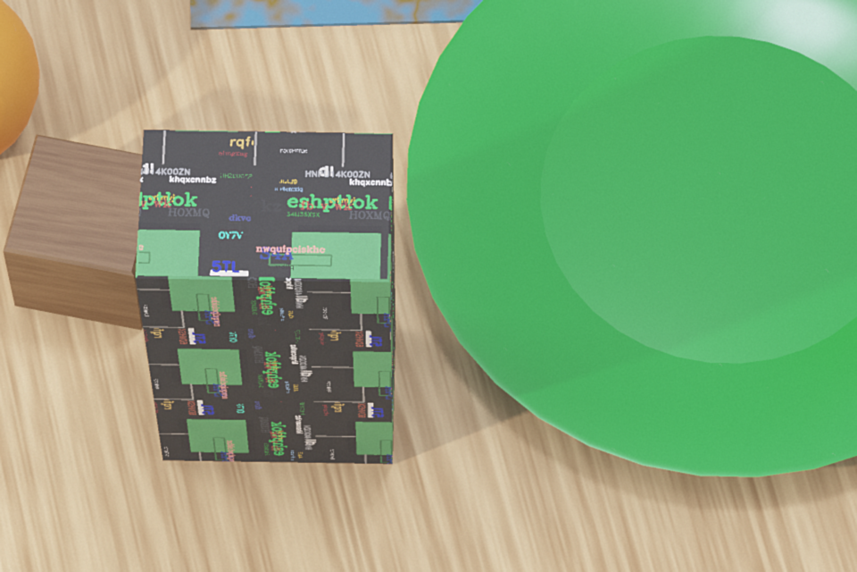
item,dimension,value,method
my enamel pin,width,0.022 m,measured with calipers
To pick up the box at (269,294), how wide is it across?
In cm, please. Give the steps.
Distance from the camera ≈ 149.5 cm
Edge pixels: (138, 294), (394, 298)
Span in the image = √((394 − 138)² + (298 − 294)²) = 256 px
Focal length ≈ 4010 px
True span = distance from the camera × span in the image / focal length = 149.5 × 256 / 4010 = 9.5 cm
